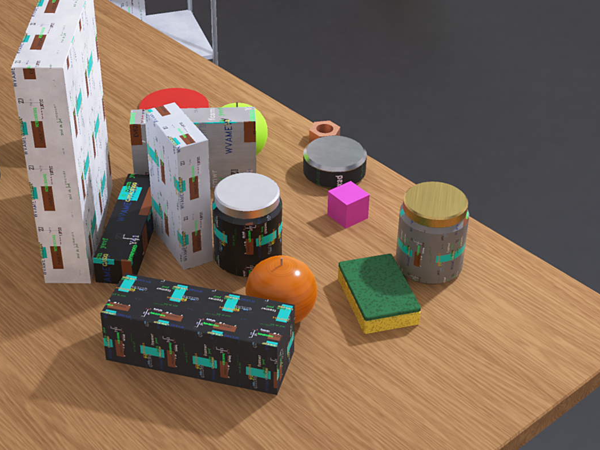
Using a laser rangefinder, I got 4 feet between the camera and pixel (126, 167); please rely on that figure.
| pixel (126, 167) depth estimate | 4 feet |
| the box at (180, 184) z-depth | 3 feet |
